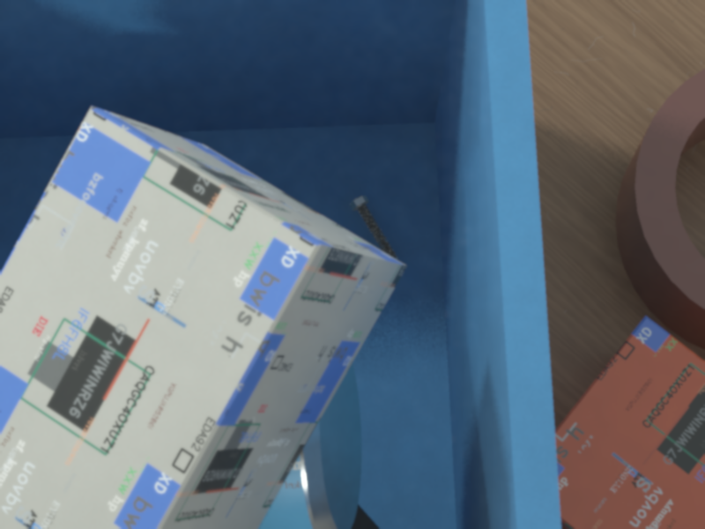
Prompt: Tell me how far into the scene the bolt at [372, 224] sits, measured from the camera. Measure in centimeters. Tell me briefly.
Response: Looks like 71.3 cm.

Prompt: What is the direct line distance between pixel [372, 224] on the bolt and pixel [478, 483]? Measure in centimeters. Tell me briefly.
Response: 15.5 cm or so.

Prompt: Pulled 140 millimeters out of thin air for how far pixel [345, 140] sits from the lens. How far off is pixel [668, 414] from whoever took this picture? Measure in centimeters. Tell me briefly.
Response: Close to 63.9 cm.

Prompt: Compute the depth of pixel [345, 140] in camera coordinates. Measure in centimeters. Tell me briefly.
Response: I'd say 72.6 cm.

